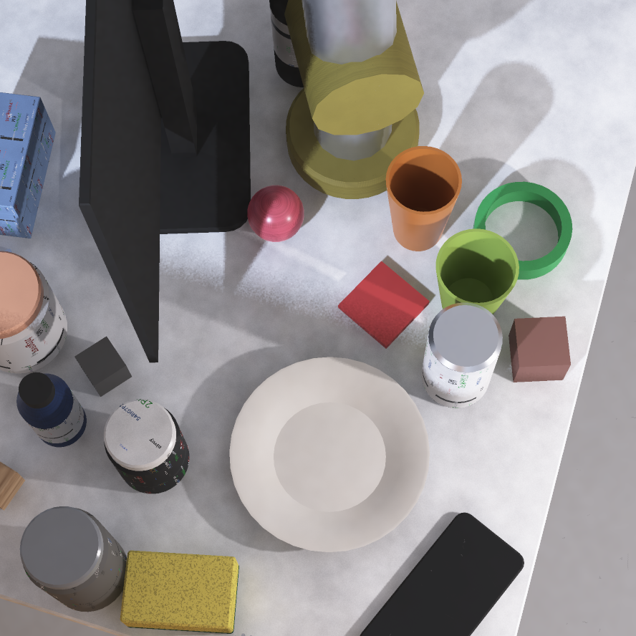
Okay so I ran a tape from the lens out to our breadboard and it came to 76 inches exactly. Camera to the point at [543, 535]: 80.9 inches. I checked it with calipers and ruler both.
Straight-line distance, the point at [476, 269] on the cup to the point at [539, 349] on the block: 4.1 inches.
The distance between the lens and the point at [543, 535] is 80.9 inches.
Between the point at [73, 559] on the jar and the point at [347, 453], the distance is 11 inches.
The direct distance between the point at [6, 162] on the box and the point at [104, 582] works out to 16.2 inches.
